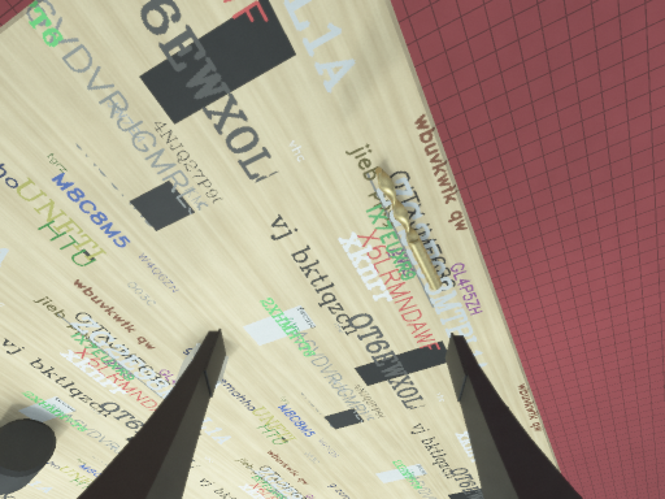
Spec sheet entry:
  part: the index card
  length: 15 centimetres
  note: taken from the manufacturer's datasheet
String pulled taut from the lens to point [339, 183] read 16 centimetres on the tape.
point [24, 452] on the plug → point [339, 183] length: 26 centimetres
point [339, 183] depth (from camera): 16 centimetres
